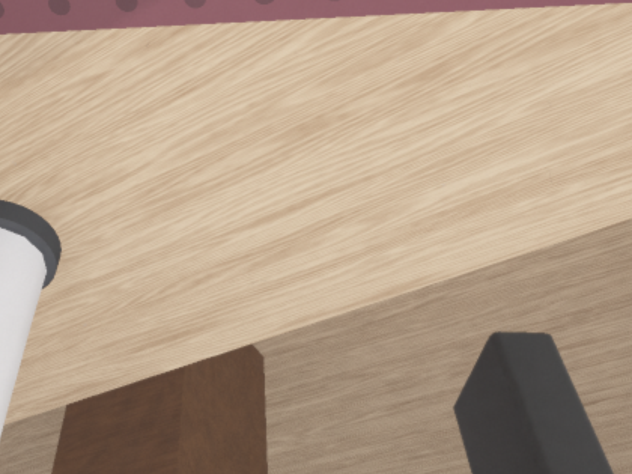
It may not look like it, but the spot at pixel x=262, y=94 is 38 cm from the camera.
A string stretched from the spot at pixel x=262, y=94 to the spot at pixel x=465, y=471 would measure 243.4 cm.
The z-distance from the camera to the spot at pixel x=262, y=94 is 38 cm.
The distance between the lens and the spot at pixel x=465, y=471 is 253.8 cm.
